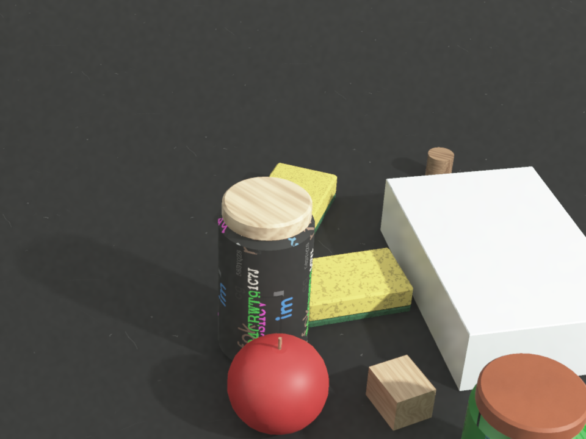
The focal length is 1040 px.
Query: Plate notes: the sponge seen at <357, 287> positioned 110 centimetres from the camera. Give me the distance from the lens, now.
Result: 110 centimetres
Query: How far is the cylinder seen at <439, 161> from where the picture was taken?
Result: 130.8 centimetres
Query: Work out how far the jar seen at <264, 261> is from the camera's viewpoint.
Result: 95.2 centimetres
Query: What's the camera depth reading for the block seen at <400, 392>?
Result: 96.8 centimetres
